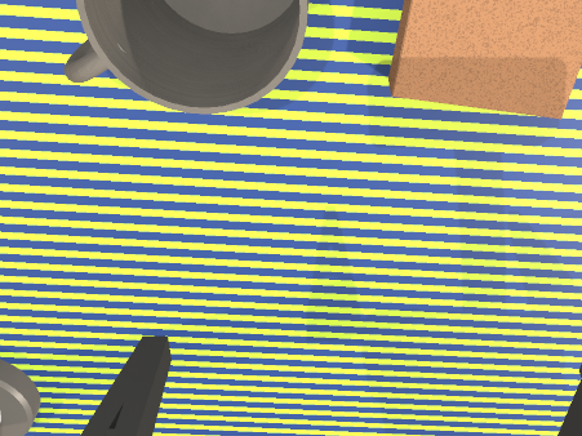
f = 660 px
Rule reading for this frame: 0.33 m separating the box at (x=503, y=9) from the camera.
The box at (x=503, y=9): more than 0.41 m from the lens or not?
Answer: no
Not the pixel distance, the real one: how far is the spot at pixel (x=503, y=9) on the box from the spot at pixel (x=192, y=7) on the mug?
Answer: I get 0.16 m.
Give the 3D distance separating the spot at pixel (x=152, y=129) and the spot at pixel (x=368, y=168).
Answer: 0.13 m
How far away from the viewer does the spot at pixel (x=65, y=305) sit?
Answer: It's 0.49 m away.
